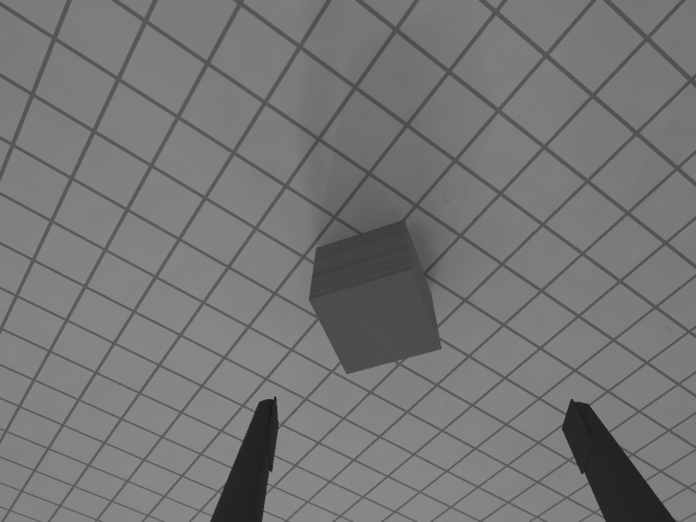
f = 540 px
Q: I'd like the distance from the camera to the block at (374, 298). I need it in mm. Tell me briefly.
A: The block at (374, 298) is at a depth of 138 millimeters.
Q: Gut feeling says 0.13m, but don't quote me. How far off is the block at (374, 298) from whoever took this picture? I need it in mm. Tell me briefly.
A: Relative to the camera, the block at (374, 298) sits at a depth of 138 millimeters.
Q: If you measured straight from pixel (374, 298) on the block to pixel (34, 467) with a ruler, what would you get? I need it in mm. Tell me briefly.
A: Between pixel (374, 298) on the block and pixel (34, 467), the distance is 172 millimeters.
